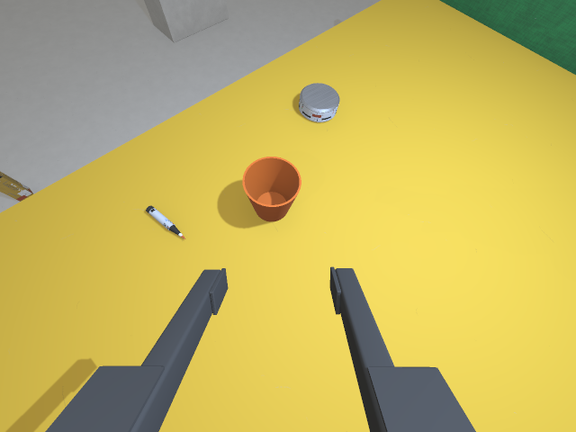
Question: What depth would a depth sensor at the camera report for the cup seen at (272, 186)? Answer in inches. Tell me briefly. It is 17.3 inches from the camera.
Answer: The depth is 17.3 inches.

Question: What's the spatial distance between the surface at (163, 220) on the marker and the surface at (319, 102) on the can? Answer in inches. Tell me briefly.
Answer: I get 14.9 inches.

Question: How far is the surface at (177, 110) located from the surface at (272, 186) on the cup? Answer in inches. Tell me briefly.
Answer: 57.6 inches

